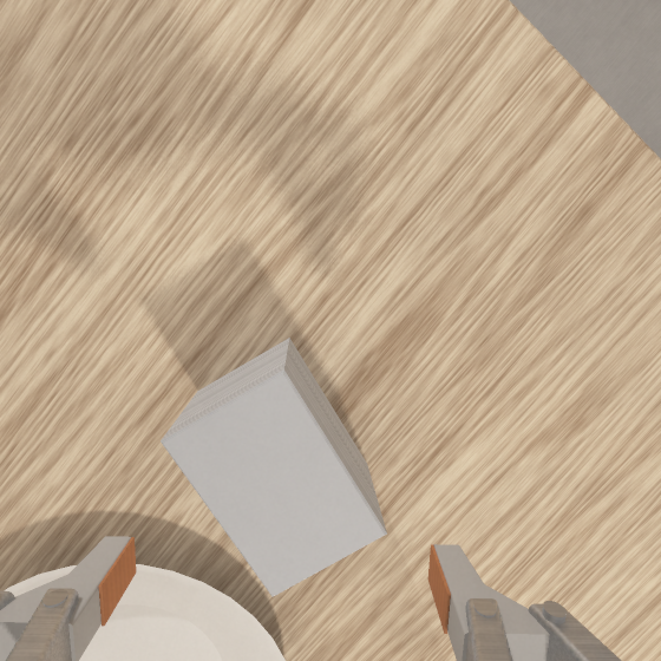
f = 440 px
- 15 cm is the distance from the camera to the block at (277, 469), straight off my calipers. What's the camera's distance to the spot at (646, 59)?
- Around 102.4 cm
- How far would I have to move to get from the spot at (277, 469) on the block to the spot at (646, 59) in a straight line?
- Around 133.7 cm
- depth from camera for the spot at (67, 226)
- Around 18.2 cm
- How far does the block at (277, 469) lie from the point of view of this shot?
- 15 cm
